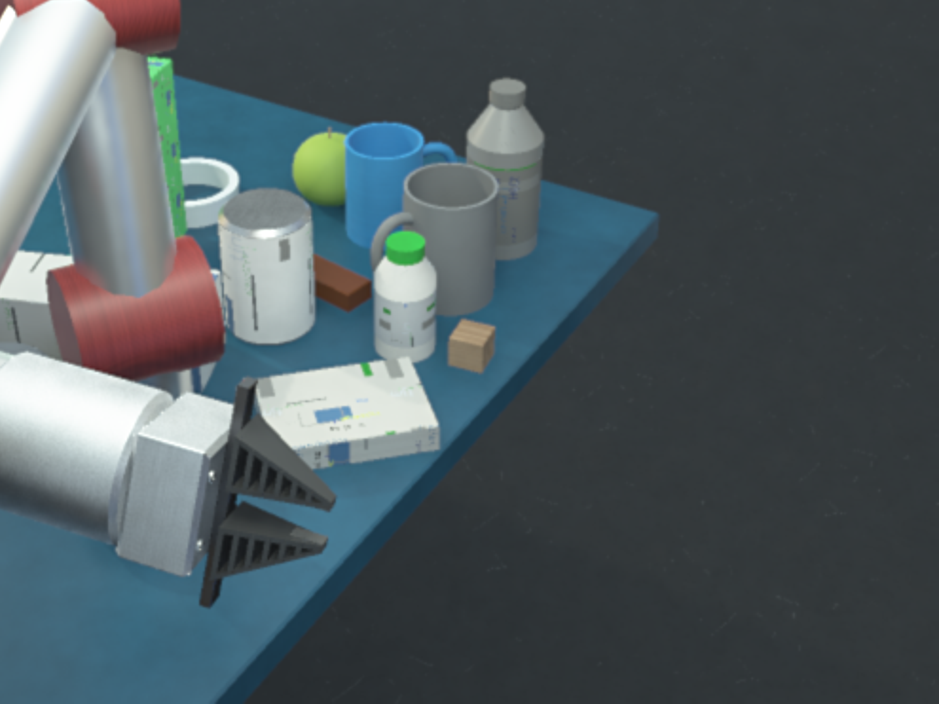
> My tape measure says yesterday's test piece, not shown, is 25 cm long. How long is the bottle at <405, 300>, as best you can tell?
About 10 cm.
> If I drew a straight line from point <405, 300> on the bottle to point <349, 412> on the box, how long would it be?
Estimated: 10.7 cm.
